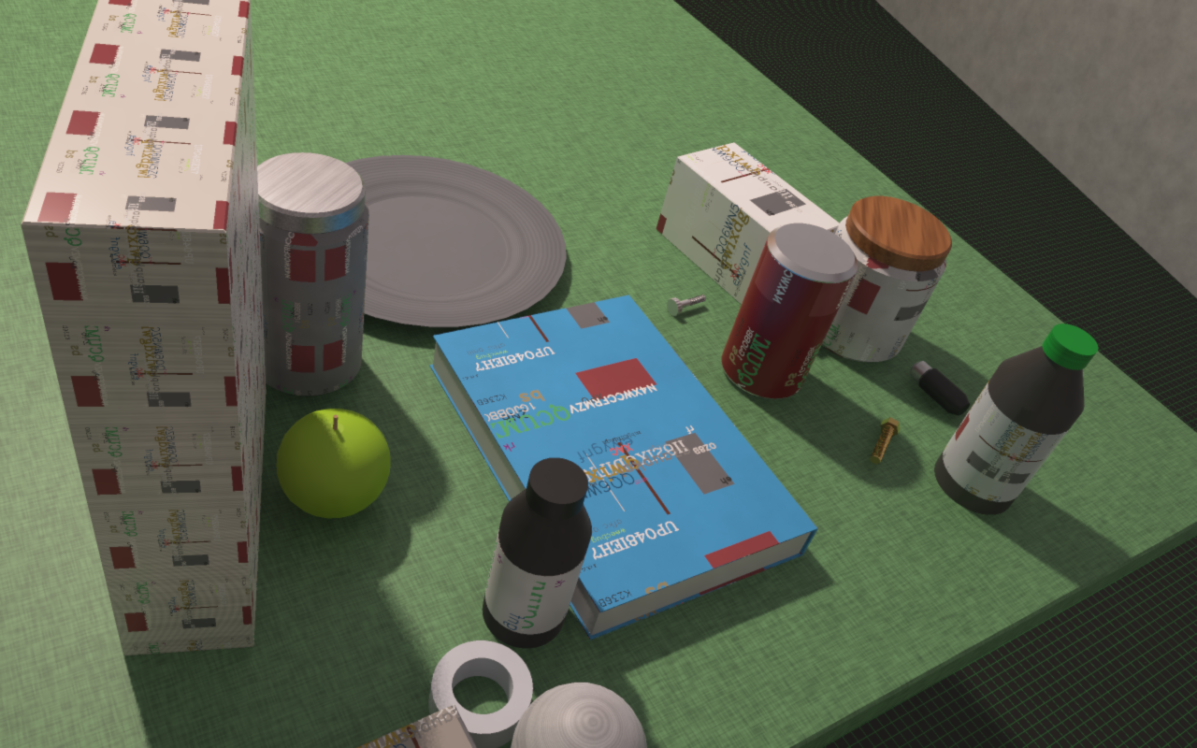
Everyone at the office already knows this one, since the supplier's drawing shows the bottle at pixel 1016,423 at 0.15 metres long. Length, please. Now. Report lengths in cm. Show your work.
True size = 15.0 cm (your figure)
No estimate is needed, so the answer is 15.0 cm.
